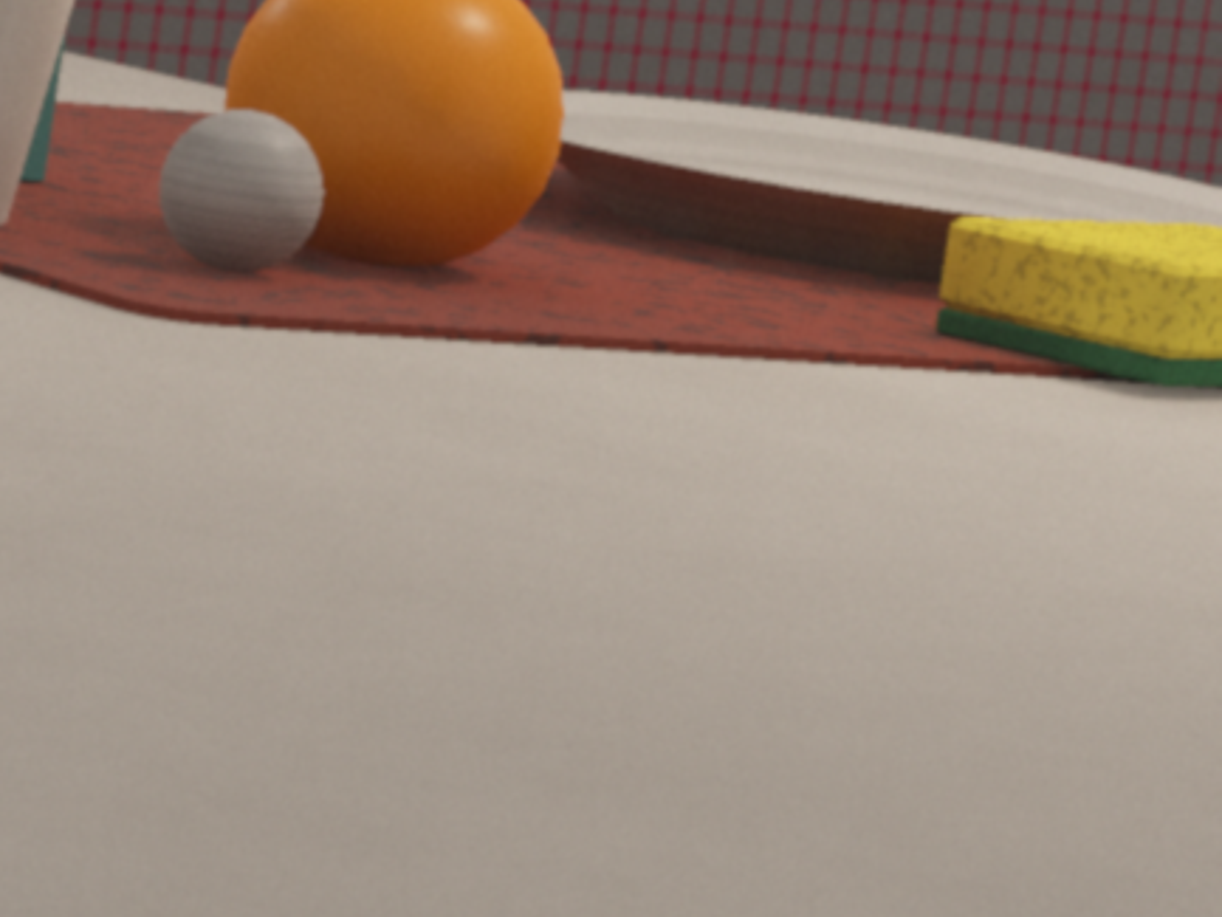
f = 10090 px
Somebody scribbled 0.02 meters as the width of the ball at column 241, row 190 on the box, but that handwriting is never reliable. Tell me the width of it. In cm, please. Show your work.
Distance from the camera ≈ 210.6 cm
Opposite edges: (159, 191), (320, 191)
Span in pixels = 320 − 159 = 161 px
Physical span = distance from the camera × span in pixels ÷ focal length = 210.6 × 161 ÷ 10090 = 3.4 cm
